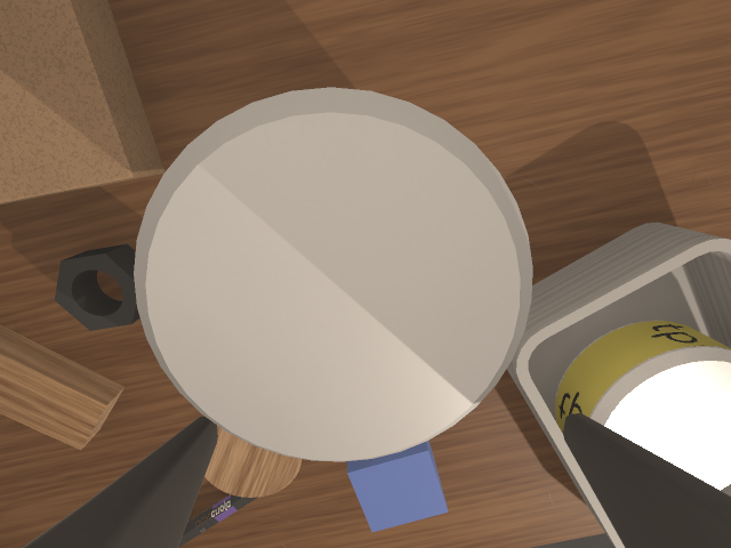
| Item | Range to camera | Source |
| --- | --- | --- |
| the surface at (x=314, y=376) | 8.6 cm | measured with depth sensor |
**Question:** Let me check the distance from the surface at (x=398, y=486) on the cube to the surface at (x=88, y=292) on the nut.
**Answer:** 19 cm

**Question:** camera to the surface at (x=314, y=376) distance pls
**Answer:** 8.6 cm

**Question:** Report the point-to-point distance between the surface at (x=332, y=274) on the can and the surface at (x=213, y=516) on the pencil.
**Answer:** 24.6 cm

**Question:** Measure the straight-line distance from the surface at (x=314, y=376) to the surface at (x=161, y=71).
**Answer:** 17.1 cm

